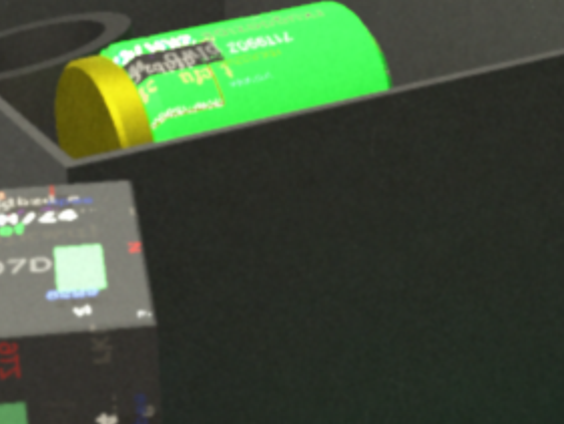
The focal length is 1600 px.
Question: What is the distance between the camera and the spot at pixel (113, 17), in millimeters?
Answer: Around 755 millimetres.

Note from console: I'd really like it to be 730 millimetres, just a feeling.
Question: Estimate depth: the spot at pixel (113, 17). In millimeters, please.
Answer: Around 755 millimetres.

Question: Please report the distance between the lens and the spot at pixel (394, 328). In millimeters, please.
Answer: Around 583 millimetres.

